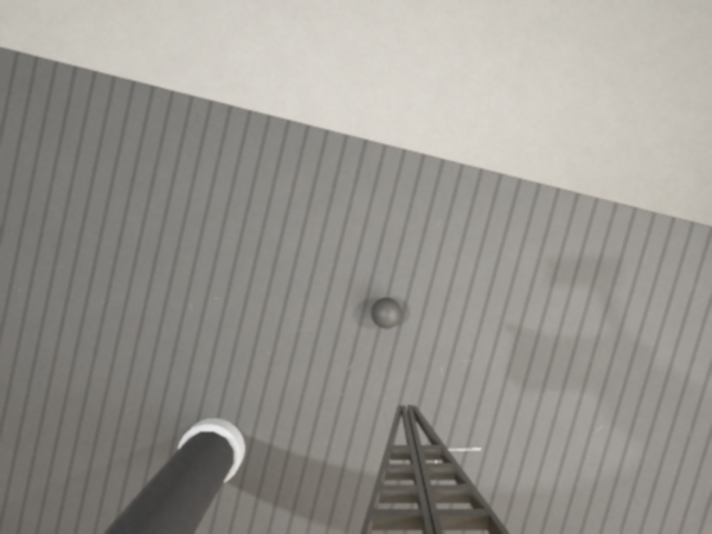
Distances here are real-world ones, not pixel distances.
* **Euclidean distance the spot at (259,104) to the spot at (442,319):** 1037 mm
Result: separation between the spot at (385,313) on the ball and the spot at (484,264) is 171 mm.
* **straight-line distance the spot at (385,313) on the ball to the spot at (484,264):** 171 mm
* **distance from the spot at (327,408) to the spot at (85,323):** 392 mm
